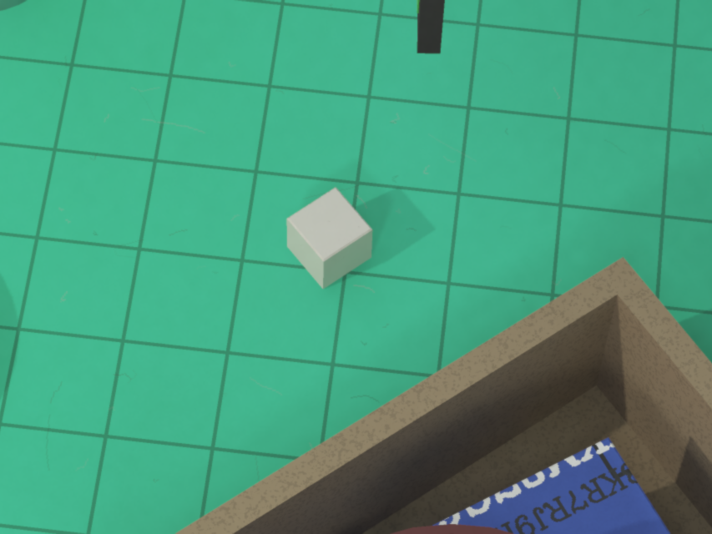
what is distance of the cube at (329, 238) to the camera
Estimated at 960 millimeters.
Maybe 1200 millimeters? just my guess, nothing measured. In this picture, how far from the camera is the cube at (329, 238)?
About 960 millimeters from the camera.
